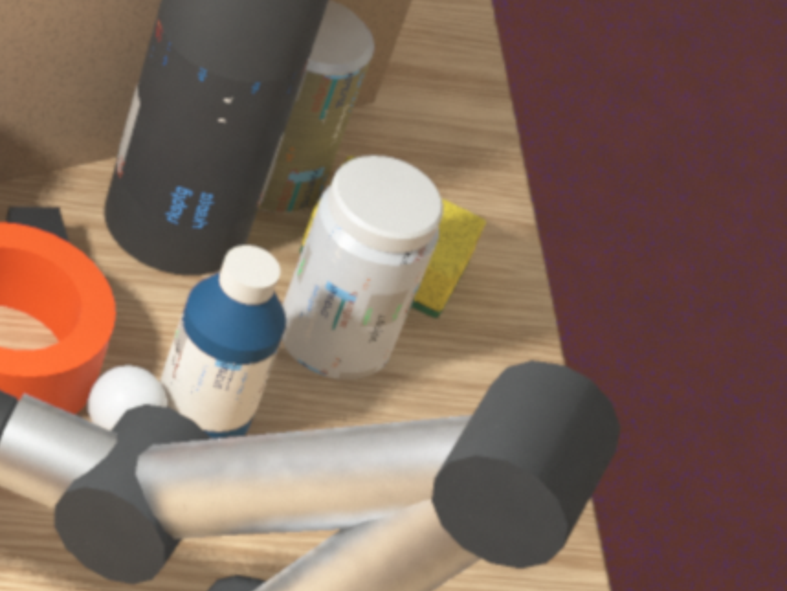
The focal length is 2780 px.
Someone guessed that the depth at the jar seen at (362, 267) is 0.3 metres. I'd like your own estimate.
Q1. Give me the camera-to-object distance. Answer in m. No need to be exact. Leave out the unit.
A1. 1.5

